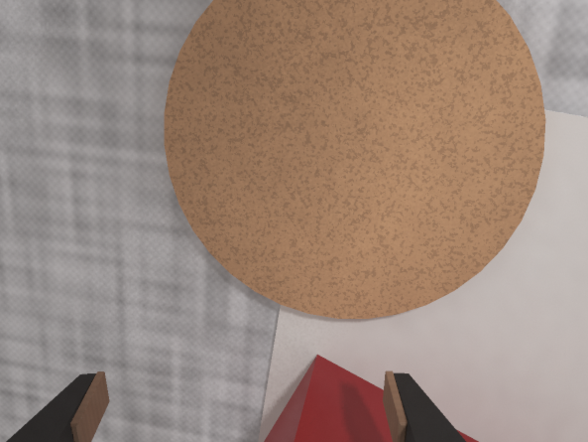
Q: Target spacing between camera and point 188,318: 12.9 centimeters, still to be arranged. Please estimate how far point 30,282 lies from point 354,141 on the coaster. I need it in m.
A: 0.119 meters
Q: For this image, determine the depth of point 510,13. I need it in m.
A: Approximately 0.123 meters.
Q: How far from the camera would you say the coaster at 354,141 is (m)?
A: 0.133 meters.
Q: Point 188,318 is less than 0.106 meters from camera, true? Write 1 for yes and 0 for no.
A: 0
